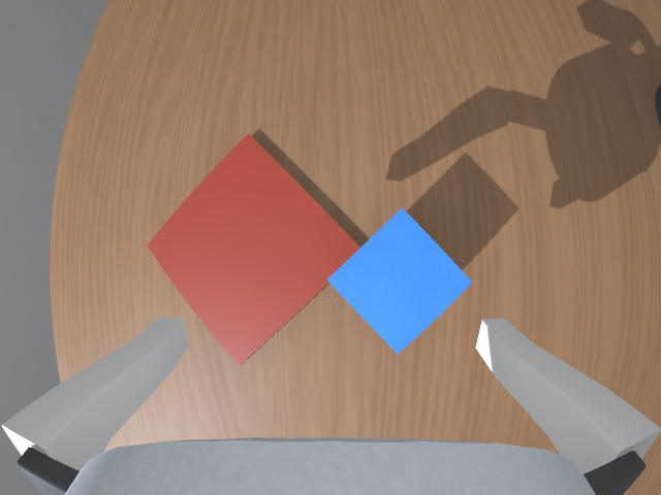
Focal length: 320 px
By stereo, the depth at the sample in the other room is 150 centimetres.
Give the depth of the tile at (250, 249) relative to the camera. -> Approx. 19 centimetres
